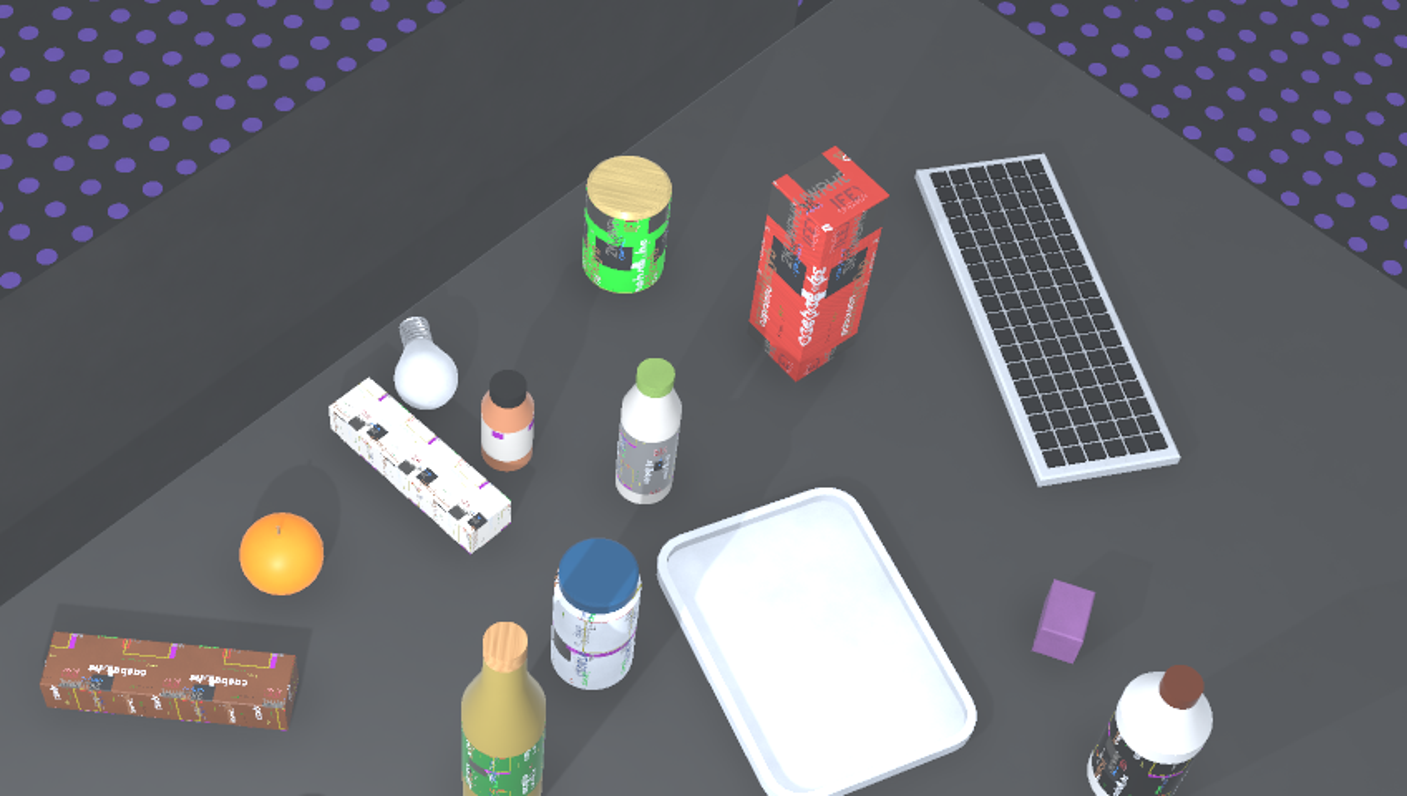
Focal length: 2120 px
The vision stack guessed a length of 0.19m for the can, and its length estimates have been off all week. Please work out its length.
~0.12m.
